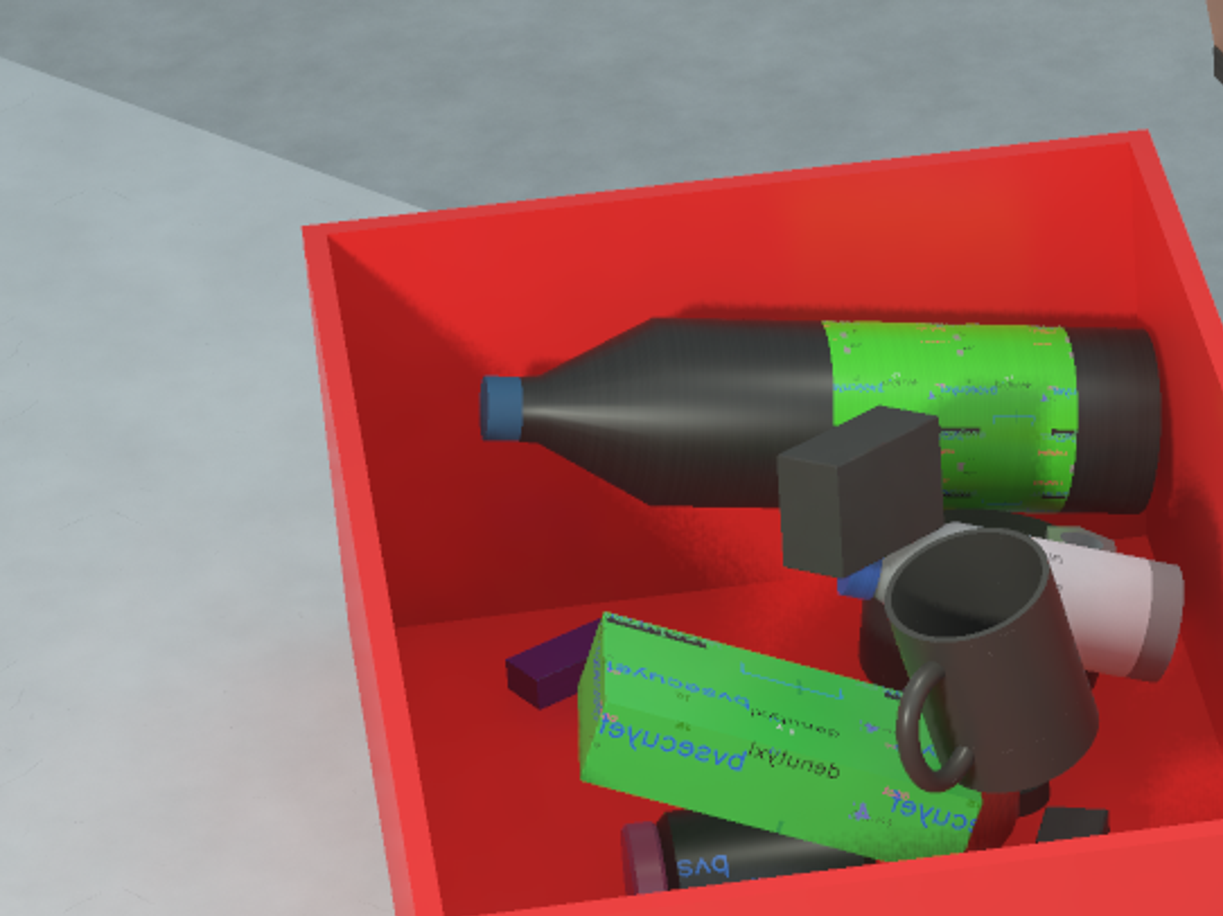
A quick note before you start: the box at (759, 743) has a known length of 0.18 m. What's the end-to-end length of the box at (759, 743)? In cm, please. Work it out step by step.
Real size ≈ 18.0 cm (given)
Answer: 18.0 cm
